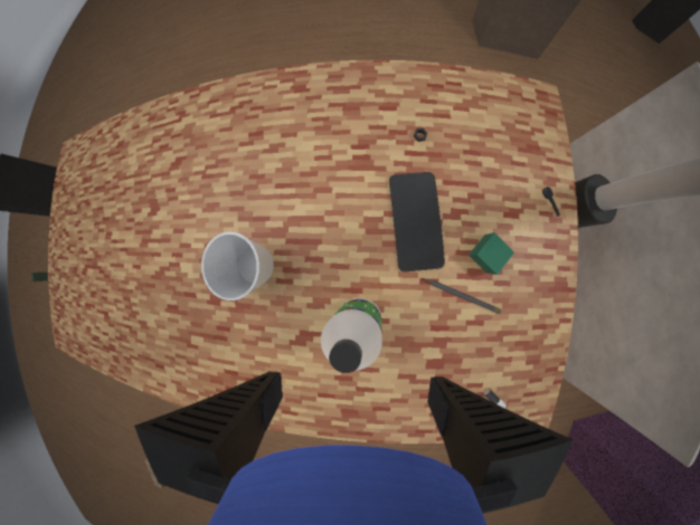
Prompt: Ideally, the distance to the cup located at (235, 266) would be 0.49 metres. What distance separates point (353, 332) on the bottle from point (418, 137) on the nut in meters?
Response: 0.3

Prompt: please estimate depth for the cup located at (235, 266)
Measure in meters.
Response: 0.422

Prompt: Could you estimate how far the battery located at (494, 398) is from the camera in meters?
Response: 0.377

